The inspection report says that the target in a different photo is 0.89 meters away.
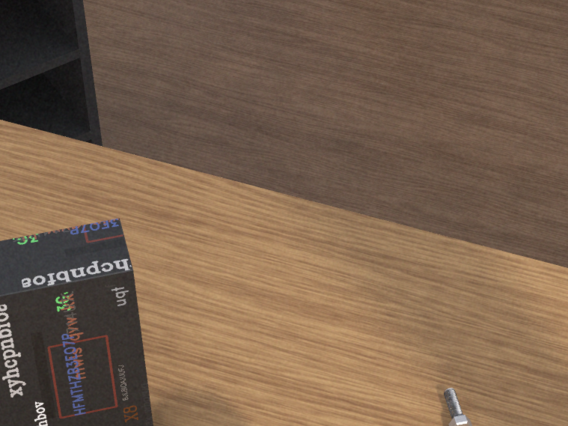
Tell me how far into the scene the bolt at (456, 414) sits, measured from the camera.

Approx. 1.96 meters

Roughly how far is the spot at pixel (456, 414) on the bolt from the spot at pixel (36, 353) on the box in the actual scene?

Approx. 0.35 meters

